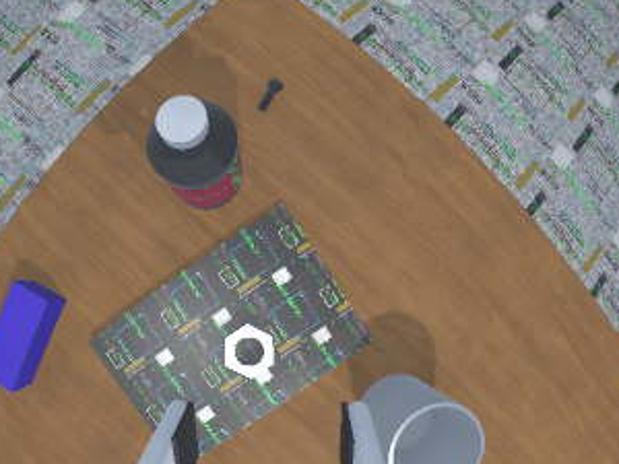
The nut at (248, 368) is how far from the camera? Maybe 34.7 cm.
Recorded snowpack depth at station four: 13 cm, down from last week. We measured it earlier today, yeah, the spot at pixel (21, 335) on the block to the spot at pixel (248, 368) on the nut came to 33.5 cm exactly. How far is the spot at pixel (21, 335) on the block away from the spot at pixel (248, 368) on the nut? It's 33.5 cm, as stated.
